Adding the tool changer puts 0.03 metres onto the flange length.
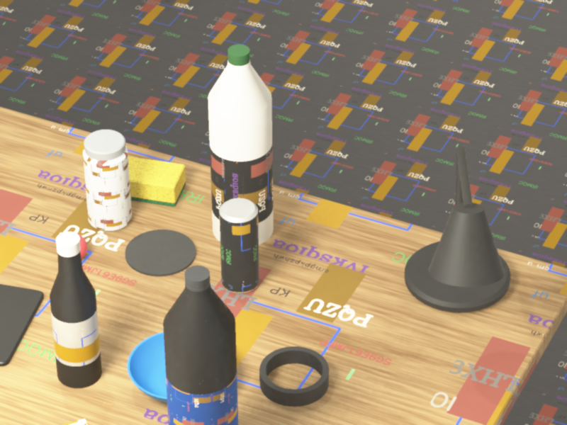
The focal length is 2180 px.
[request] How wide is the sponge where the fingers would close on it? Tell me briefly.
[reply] roughly 0.08 metres
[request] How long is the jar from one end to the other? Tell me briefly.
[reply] About 0.15 metres.
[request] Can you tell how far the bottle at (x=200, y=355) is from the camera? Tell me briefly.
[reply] That's 2.62 metres.
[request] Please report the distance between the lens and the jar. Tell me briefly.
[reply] It's roughly 3.09 metres from the lens.
